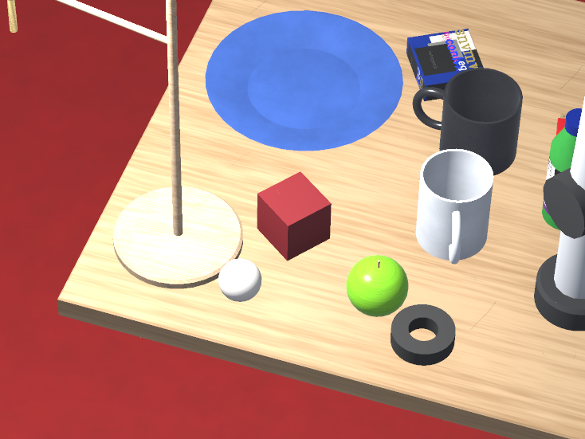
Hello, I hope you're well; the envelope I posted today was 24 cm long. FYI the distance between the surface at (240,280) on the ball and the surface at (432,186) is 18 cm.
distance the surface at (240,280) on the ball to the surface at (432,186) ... 18 cm.
